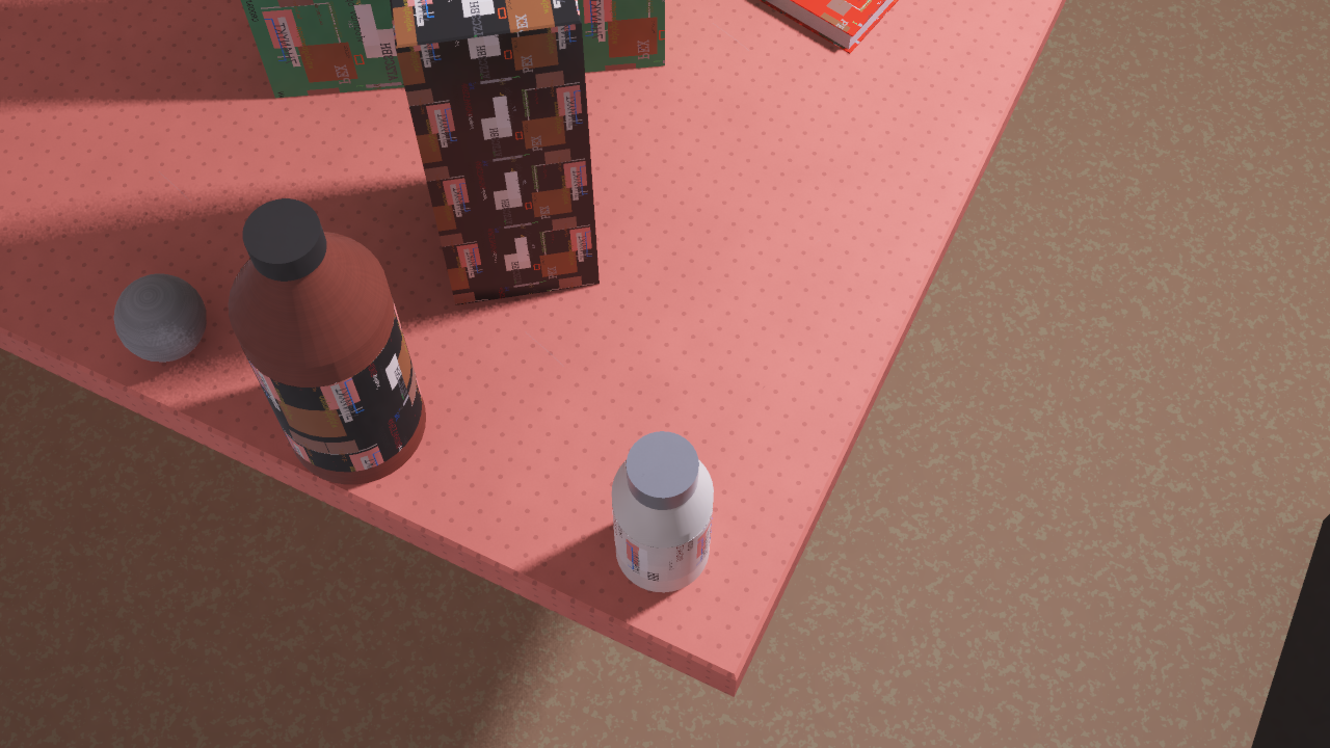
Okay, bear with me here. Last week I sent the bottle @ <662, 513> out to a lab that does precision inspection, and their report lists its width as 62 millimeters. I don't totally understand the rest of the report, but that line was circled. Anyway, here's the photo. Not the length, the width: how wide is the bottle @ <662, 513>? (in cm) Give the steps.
True size ≈ 6.2 cm (from the question)
So the width is 6.2 cm.
